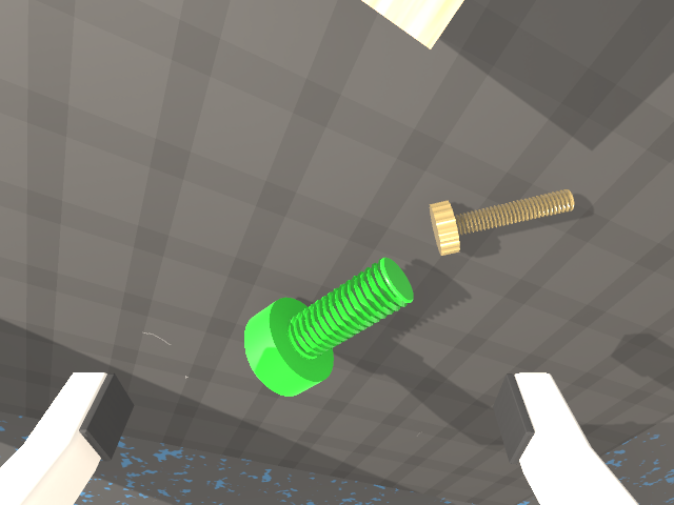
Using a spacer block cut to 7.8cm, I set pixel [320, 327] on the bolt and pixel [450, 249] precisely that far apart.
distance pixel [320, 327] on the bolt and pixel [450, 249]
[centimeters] 7.8cm.
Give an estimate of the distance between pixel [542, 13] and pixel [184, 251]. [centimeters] 20.4cm.
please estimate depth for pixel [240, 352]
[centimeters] 29cm.
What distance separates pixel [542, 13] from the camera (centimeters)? 16.4cm.
